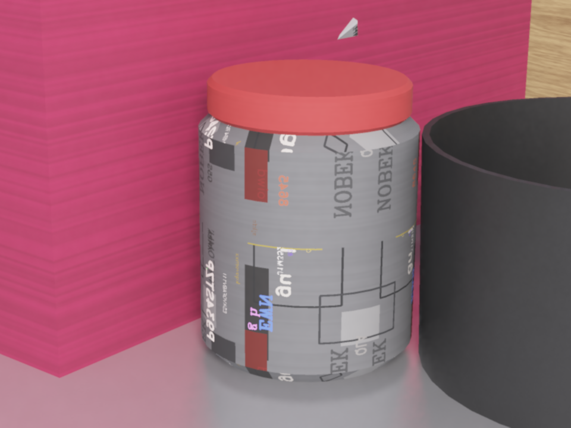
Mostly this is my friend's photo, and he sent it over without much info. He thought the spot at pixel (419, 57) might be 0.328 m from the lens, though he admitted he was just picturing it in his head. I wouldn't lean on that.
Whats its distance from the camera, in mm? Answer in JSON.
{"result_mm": 649}
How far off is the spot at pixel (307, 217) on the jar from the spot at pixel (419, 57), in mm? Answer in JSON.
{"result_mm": 219}
